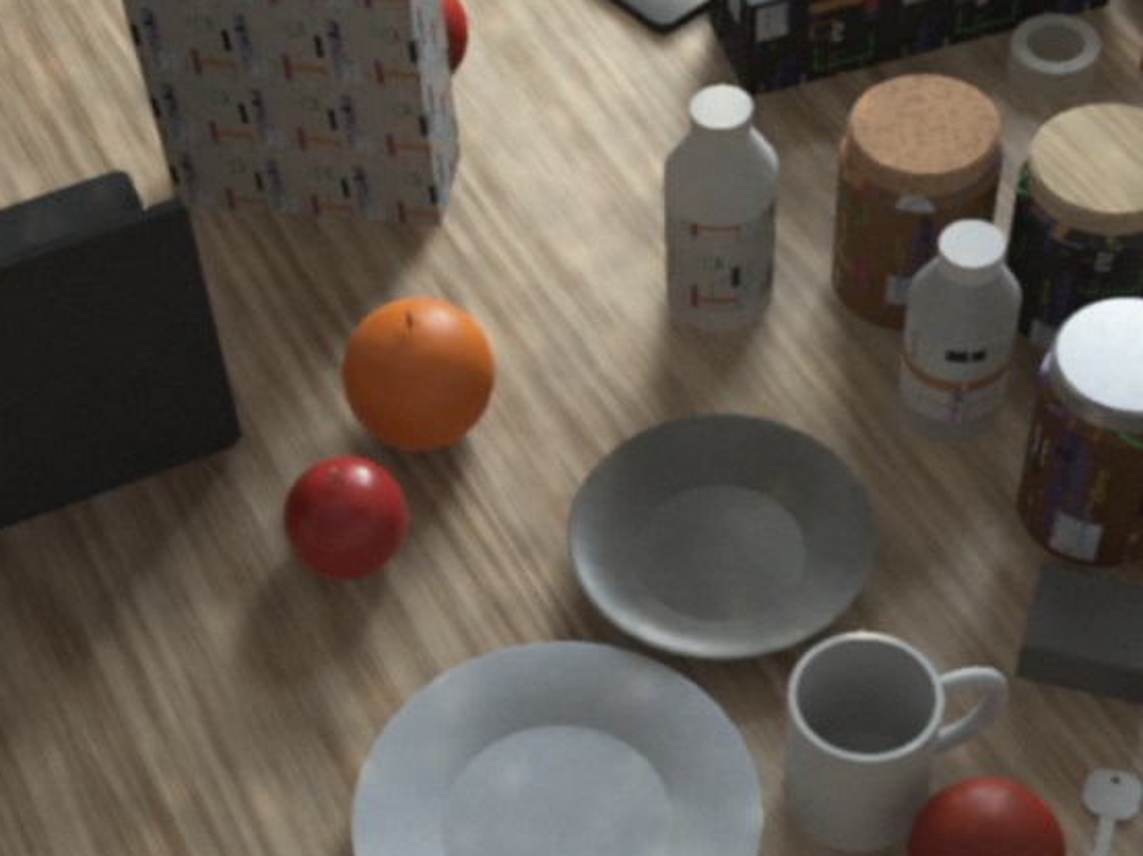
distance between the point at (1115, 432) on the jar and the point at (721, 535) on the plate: 7.8 inches
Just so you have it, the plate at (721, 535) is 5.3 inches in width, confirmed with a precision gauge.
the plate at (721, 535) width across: 5.3 inches
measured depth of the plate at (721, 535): 38.6 inches
